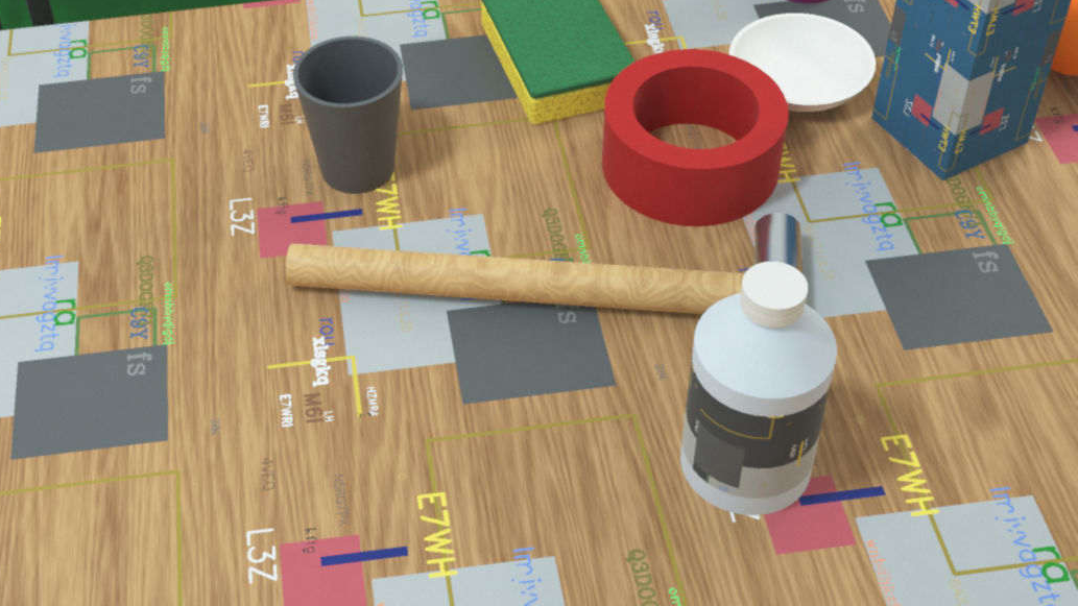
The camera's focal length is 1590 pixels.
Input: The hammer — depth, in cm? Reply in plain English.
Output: It's 91cm away.
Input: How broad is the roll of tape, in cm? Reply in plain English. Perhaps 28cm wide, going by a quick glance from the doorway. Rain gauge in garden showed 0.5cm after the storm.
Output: Somewhere near 10.6cm.
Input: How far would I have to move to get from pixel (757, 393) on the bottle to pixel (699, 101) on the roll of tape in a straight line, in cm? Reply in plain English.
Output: I get 30.8cm.
